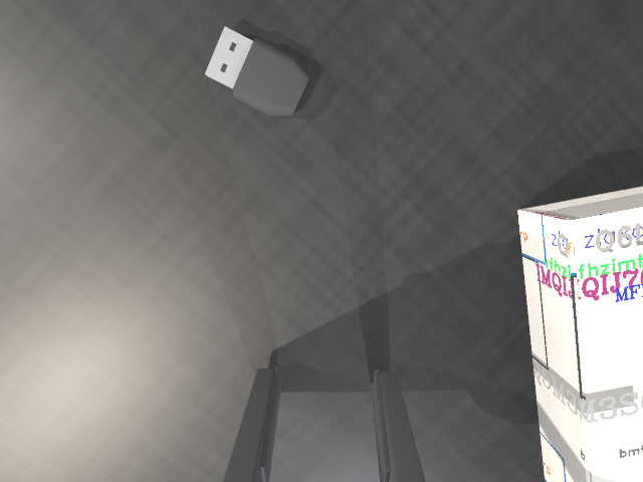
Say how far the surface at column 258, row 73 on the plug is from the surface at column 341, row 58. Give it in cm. 2.5 cm
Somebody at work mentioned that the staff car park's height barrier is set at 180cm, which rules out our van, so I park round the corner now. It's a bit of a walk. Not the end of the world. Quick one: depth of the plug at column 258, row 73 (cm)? 11.4 cm
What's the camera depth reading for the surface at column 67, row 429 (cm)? 14.1 cm
